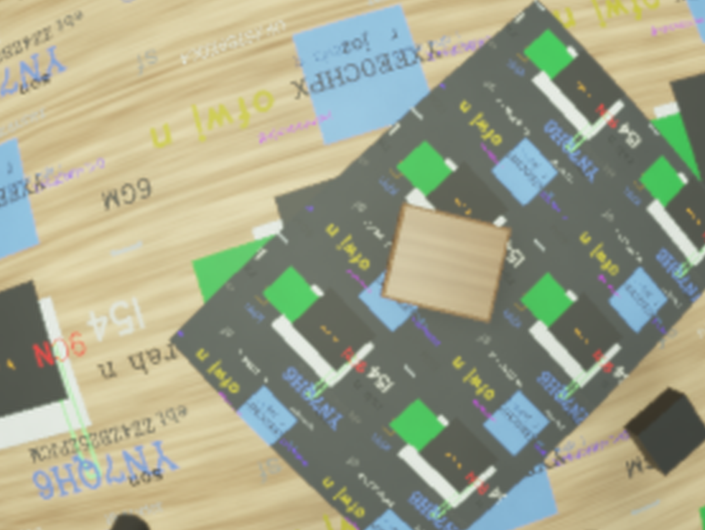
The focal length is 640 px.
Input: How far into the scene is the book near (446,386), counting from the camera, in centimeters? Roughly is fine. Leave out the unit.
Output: 26
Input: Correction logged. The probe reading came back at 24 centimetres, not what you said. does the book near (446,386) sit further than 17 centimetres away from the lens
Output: yes
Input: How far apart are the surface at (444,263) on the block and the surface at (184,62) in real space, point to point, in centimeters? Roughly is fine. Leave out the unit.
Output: 14
